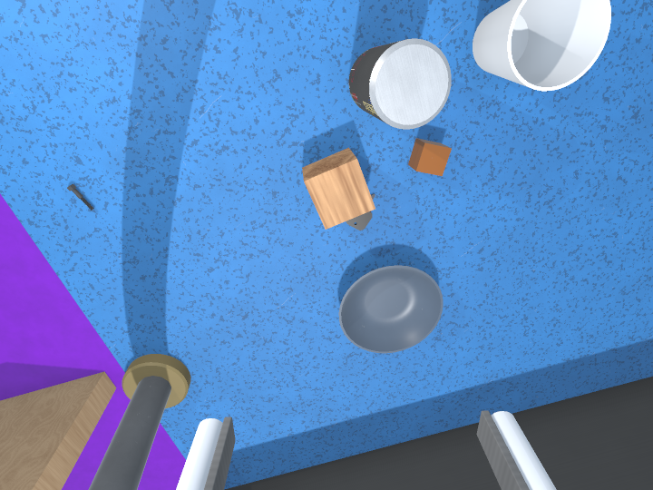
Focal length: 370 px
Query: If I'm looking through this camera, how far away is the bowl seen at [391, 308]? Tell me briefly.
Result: About 52.6 centimetres from the camera.
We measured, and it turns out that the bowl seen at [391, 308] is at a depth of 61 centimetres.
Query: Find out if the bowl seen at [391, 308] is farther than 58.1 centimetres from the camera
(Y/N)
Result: Y
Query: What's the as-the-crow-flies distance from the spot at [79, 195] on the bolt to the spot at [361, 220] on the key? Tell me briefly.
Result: 37.7 centimetres
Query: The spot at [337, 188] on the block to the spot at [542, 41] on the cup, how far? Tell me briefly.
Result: 29.3 centimetres
